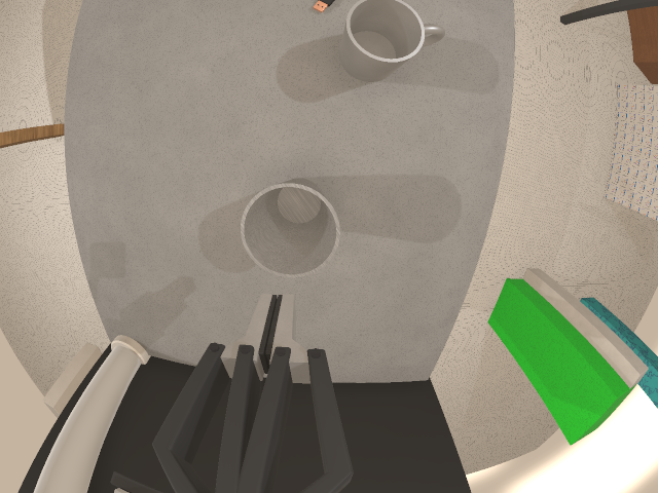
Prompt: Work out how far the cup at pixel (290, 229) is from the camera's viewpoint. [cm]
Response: 29.8 centimetres

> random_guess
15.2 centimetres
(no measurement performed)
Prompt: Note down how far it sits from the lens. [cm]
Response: 29.8 centimetres

